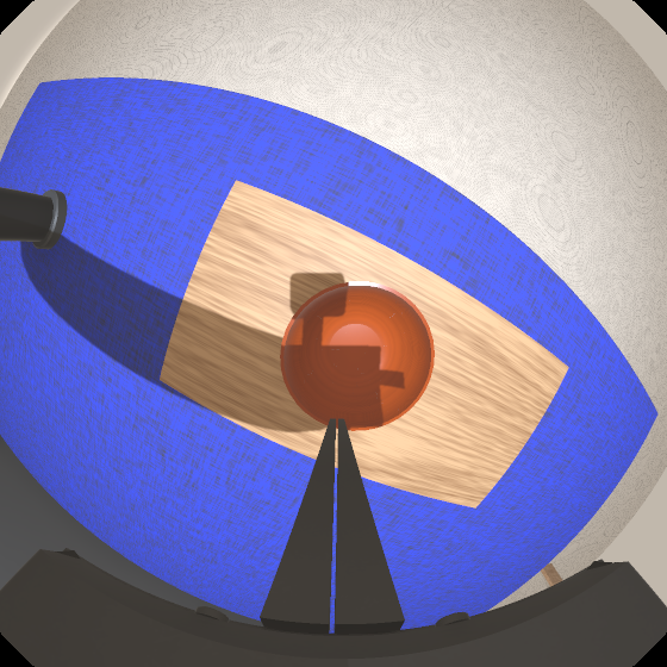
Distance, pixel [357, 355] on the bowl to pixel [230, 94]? 12.9 in.
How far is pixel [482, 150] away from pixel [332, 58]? 30.8 in.
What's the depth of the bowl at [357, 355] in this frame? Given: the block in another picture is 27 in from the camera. 10.5 in.
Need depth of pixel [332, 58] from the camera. 32 in.
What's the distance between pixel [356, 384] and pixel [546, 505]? 17 in.
